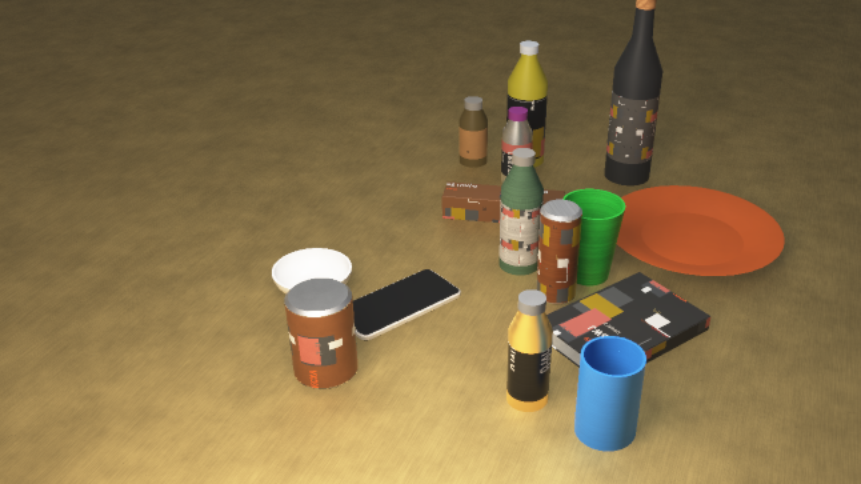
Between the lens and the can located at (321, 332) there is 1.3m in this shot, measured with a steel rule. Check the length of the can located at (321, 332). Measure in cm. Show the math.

Distance = 130.0 cm (your figure)
Opposite edges: (315, 279), (330, 387)
Span in pixels = sqrt((330 - 315)^2 + (387 - 279)^2) = 109 px
Focal length ≈ 900 px
Real span = distance * span in pixels / focal length = 130.0 * 109 / 900 = 15.7 cm
